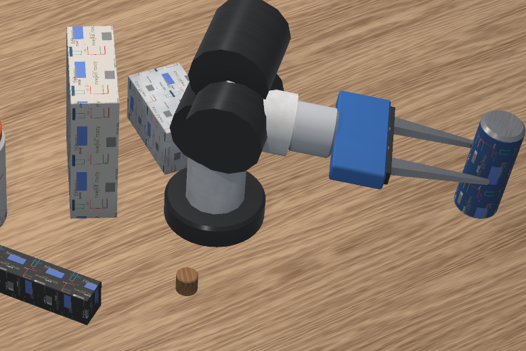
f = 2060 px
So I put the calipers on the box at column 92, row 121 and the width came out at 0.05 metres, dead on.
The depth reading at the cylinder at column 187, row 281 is 1.96 metres.
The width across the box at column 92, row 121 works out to 0.05 metres.
